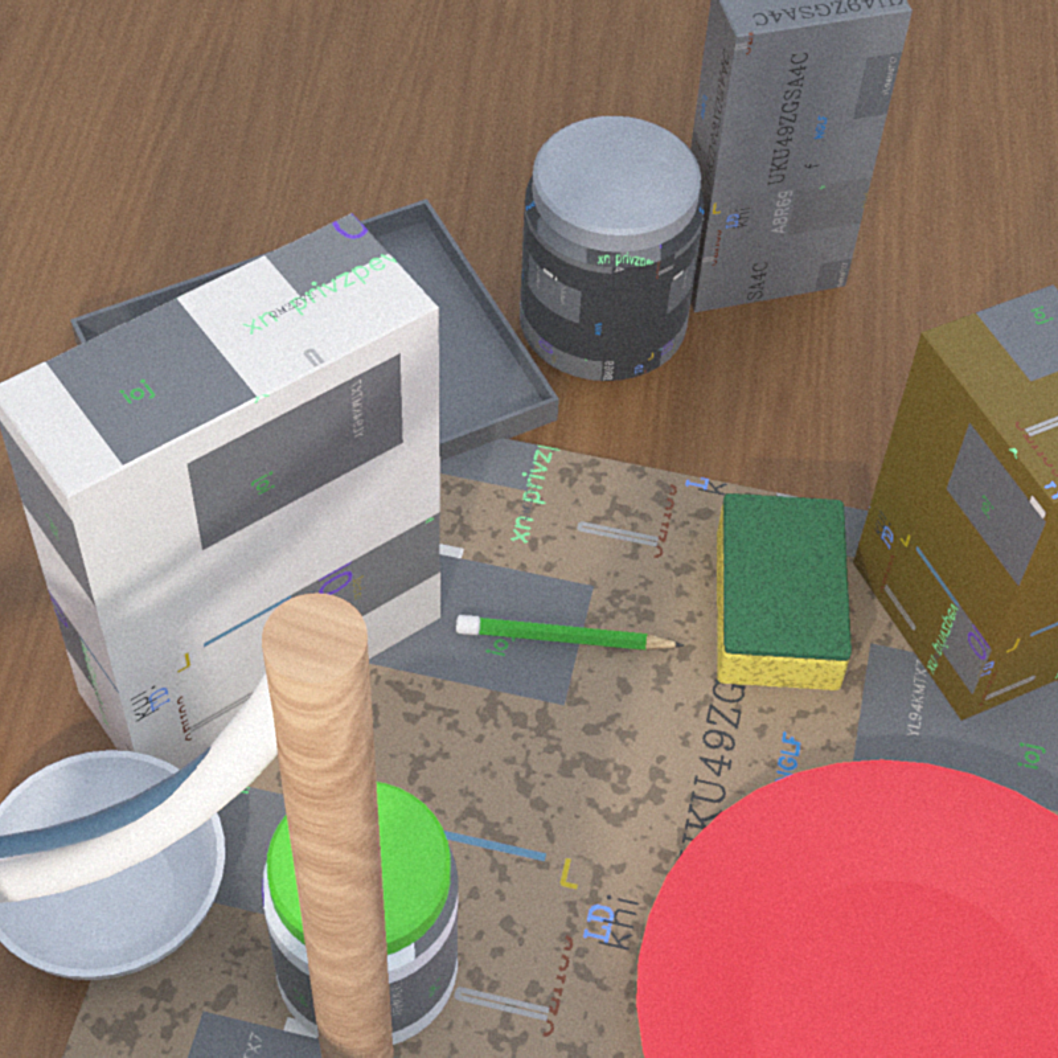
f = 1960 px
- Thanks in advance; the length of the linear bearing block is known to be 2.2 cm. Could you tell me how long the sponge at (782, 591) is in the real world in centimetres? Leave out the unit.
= 9
